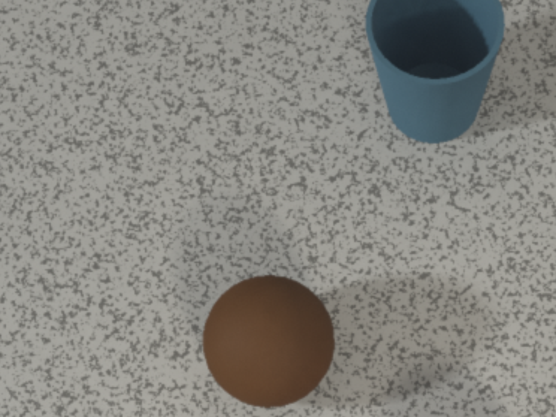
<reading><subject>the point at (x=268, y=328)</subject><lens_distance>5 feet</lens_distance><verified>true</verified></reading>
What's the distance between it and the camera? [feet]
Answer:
5
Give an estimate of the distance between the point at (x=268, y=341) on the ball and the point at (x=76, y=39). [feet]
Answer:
1
